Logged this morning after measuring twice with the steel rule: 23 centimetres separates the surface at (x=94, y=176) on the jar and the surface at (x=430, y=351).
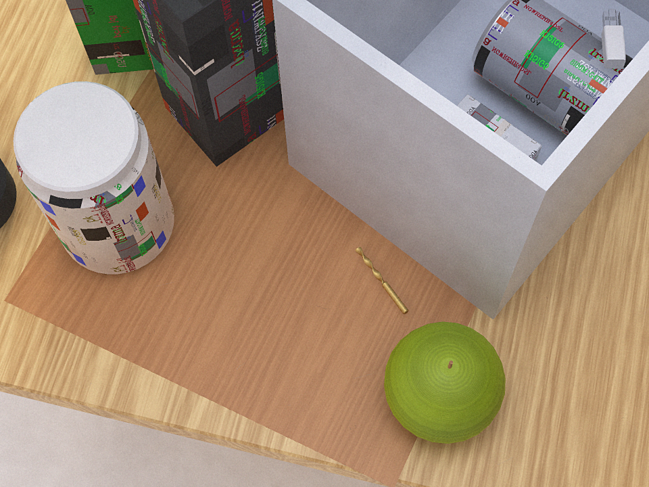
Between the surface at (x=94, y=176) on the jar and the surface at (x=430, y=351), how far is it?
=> 23 centimetres
